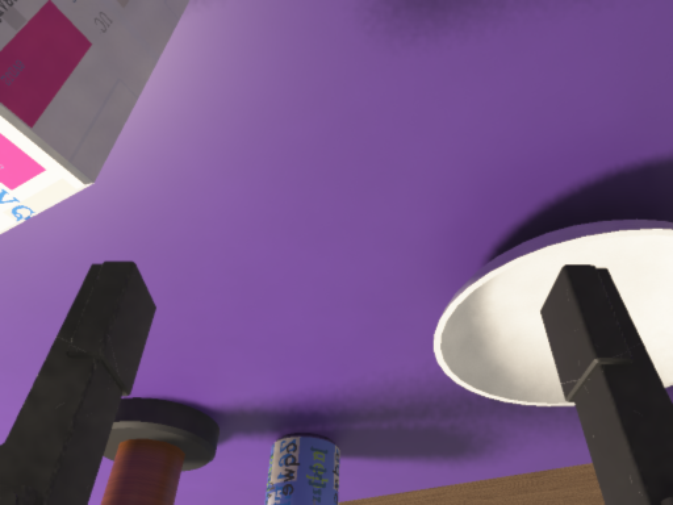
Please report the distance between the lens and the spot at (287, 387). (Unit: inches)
13.2
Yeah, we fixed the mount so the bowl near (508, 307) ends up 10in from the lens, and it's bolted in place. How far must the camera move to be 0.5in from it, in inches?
9.5
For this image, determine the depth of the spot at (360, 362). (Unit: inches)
12.1
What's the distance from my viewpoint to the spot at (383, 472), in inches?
17.5
